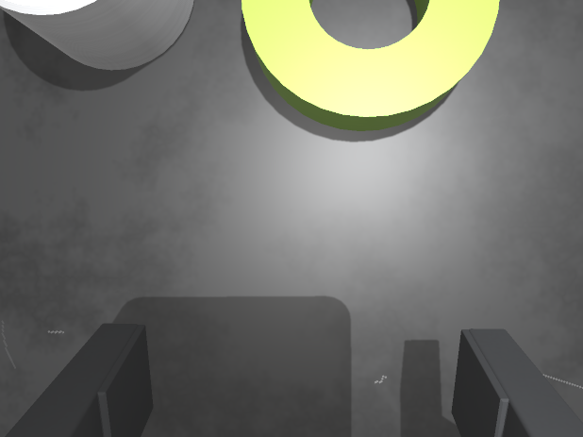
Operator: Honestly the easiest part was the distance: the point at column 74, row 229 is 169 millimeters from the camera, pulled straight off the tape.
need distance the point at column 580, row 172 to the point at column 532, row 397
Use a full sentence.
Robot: The distance from the point at column 580, row 172 to the point at column 532, row 397 is 97 millimeters.
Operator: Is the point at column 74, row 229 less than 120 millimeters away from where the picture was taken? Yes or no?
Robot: No
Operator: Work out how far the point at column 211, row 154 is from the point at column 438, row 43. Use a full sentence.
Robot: Going straight from the point at column 211, row 154 to the point at column 438, row 43 covers 76 millimeters.
